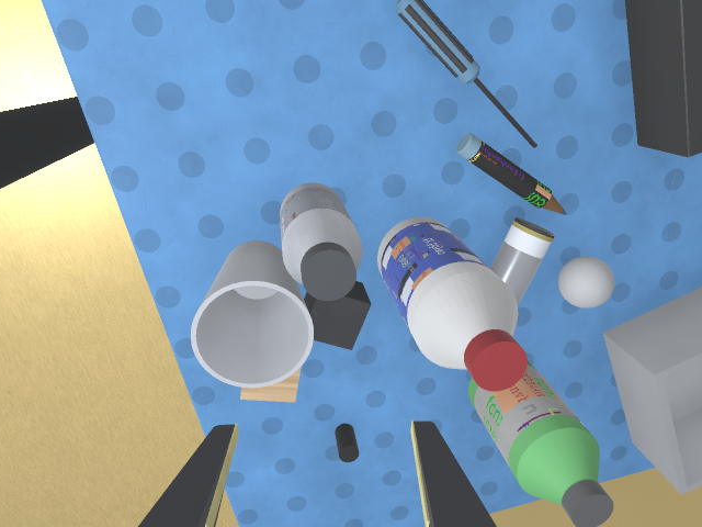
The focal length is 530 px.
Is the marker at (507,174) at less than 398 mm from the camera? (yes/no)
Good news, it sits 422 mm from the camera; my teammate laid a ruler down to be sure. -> no
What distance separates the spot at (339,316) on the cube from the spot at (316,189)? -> 102 mm
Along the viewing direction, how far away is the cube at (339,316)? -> 419 mm
